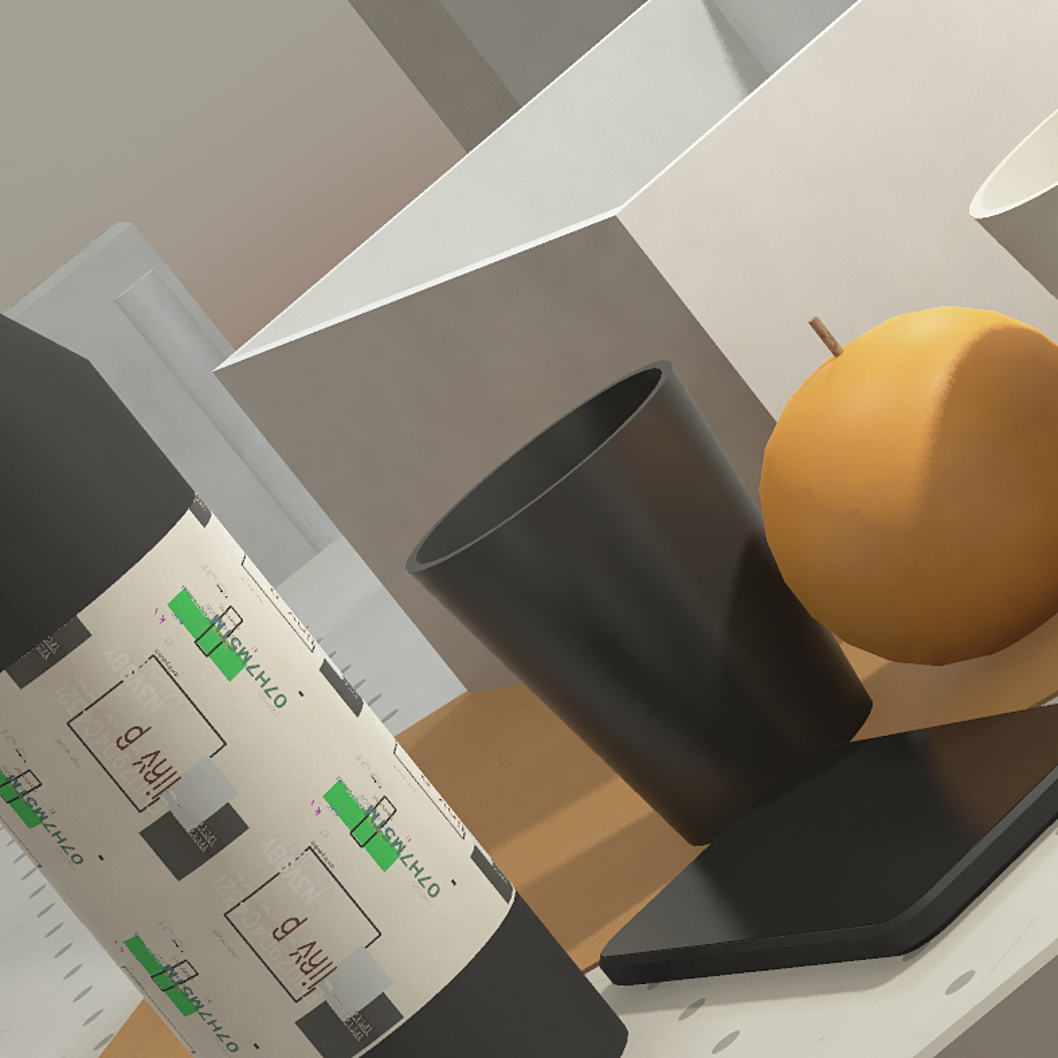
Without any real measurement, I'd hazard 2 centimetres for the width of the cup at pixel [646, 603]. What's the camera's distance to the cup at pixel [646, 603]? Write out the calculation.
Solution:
Actual size ~ 6.4 cm
Endpoints: (540, 699), (765, 535)
Size in pixels = sqrt((765 - 540)**2 + (699 - 535)**2) = 278 px
Focal length ~ 5850 px
Depth = focal length * actual size / size in pixels = 5850 * 6.4 / 278 = 134.7 cm
